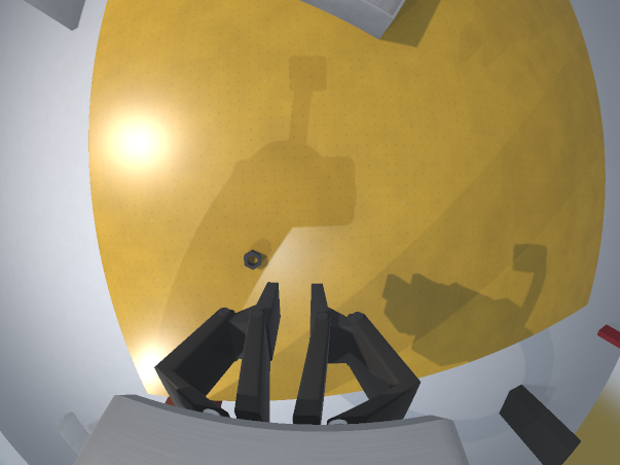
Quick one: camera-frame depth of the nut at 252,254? about 9.8 inches
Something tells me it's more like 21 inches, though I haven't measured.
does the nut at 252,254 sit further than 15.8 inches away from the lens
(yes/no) no
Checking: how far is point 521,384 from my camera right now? about 47.7 inches
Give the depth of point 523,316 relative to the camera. about 12.5 inches
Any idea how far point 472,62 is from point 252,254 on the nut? about 13.3 inches
